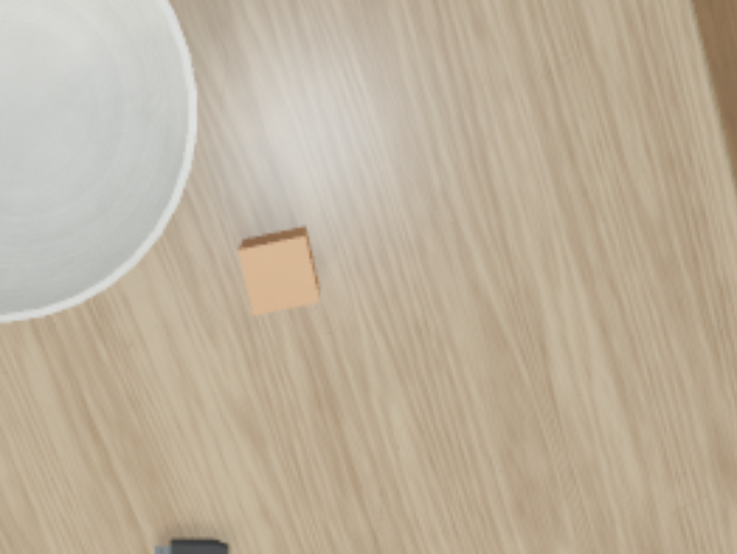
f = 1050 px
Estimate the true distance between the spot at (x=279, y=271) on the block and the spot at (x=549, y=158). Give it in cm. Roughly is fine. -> 12 cm
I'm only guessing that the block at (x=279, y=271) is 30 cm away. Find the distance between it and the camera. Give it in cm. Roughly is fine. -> 42 cm
